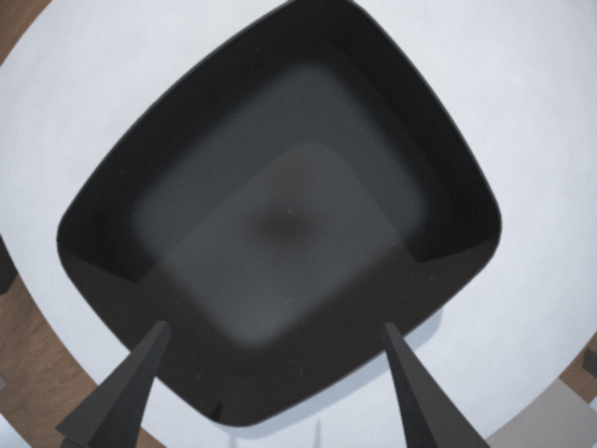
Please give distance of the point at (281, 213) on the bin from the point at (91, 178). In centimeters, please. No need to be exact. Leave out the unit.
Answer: 13
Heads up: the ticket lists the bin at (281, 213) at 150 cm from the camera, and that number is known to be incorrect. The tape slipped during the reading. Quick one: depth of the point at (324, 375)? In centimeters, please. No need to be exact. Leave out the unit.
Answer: 17
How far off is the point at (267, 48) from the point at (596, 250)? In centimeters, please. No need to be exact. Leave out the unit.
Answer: 49
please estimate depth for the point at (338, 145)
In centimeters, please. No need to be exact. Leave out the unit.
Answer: 19
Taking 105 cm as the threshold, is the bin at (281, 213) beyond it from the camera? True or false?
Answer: false
